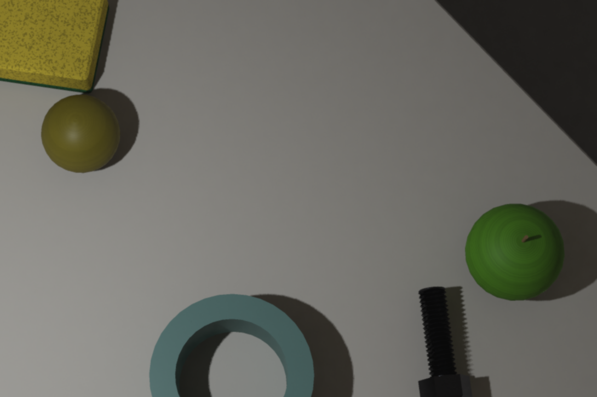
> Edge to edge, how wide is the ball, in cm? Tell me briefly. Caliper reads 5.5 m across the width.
That 5.5 m doesn't fit this picture. I'd estimate 5.5 centimeters.
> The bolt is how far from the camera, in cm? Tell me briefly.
90 centimeters or so.
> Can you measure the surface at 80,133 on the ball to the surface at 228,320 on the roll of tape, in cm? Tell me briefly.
Close to 16.8 centimeters.
